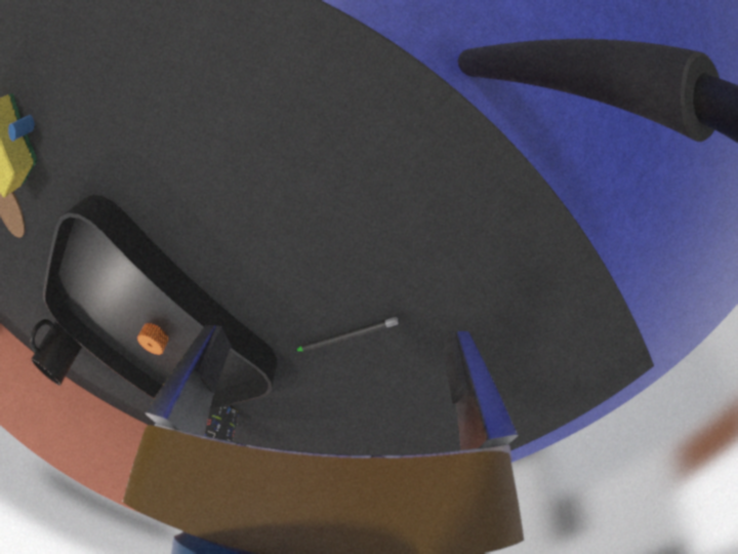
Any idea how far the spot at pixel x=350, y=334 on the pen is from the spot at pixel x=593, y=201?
118 cm
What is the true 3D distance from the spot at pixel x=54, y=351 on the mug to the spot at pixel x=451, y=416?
70.2 cm
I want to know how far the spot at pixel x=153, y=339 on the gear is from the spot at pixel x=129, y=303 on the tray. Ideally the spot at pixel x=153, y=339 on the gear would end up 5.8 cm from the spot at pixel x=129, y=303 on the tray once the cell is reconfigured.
5.4 cm
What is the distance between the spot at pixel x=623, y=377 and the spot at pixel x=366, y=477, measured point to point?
67.7 cm
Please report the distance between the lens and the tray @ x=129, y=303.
27.3 cm
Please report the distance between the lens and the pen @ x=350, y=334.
29.2 cm
